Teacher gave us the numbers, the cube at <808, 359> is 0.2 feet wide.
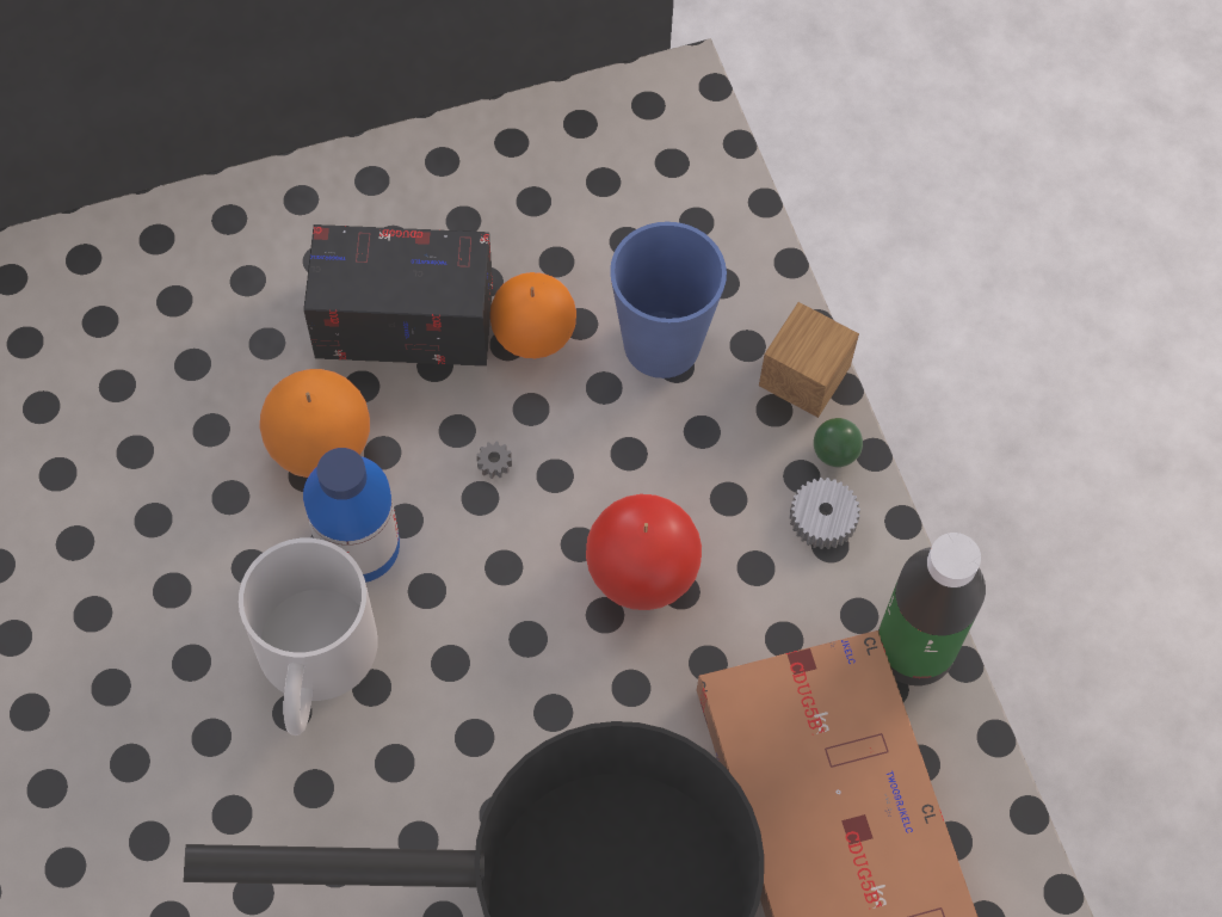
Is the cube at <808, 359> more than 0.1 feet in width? Yep.
